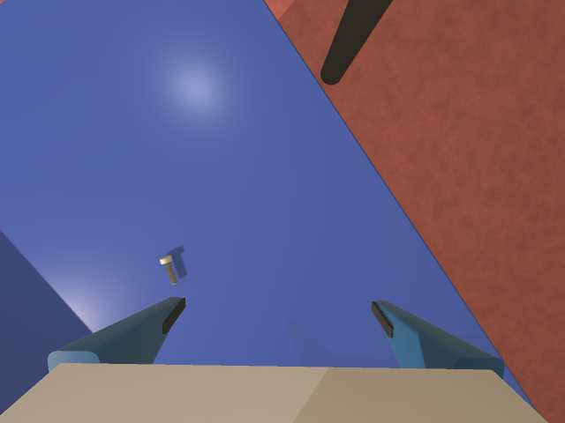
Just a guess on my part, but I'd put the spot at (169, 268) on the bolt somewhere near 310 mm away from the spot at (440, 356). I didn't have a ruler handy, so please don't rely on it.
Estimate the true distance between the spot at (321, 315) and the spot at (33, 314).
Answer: Around 306 mm, point to point.
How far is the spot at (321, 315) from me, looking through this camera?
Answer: I'd say 295 mm.
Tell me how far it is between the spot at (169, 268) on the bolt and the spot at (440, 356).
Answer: It's about 253 mm.
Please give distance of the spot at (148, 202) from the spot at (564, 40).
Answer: approx 1682 mm
